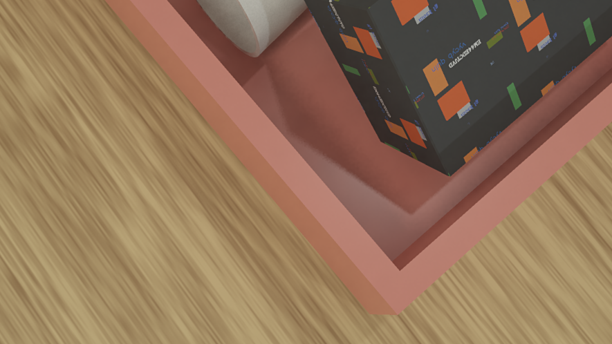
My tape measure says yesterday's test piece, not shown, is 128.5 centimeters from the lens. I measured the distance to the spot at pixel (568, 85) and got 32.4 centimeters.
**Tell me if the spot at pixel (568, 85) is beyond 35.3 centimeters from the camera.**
no

